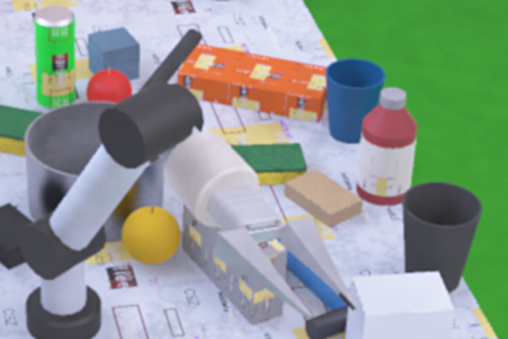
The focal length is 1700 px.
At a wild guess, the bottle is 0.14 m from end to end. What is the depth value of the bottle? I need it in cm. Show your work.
True span ≈ 15.0 cm
Endpoints: (381, 206), (394, 87)
Span in pixels = √((394 − 381)² + (206 − 87)²) = 120 px
Distance = focal length × true span / span in pixels = 1700 × 15.0 / 120 = 212.5 cm
